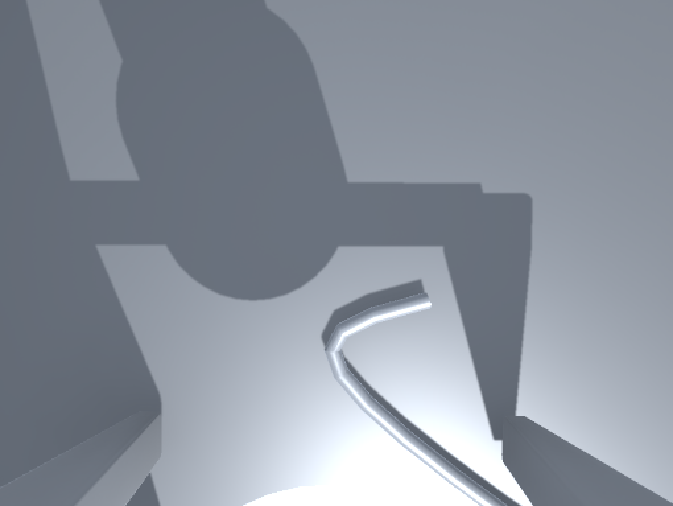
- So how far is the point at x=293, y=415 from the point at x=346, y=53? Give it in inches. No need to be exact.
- That's roughly 5 inches.
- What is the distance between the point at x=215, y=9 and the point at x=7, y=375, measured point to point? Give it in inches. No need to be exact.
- 5 inches
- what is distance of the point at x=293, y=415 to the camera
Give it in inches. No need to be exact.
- Roughly 5 inches from the viewpoint.
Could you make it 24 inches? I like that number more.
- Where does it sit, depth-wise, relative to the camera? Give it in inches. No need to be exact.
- I'd estimate 5 inches.
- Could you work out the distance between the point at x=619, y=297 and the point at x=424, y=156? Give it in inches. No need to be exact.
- My estimate is 3 inches.
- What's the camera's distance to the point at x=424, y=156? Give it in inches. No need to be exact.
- Somewhere near 5 inches.
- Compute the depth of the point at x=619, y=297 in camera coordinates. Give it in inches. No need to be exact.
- It's about 5 inches away.
